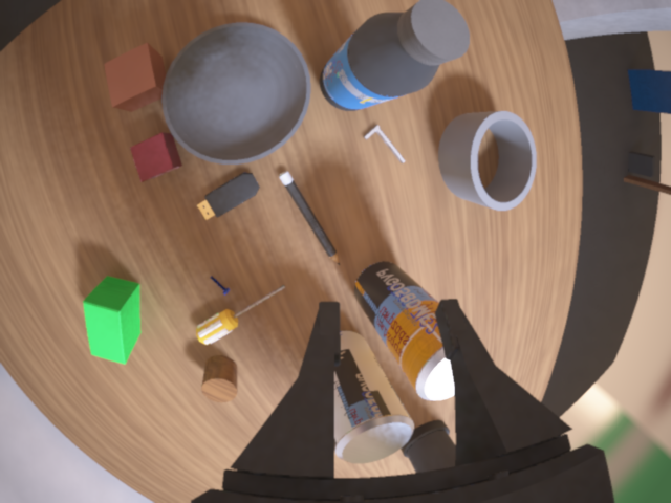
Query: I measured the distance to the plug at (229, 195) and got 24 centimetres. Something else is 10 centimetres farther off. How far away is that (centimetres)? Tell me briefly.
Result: That comes to 34 centimetres.
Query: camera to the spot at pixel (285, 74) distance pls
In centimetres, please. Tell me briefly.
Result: The depth at the spot at pixel (285, 74) is 21.5 centimetres.
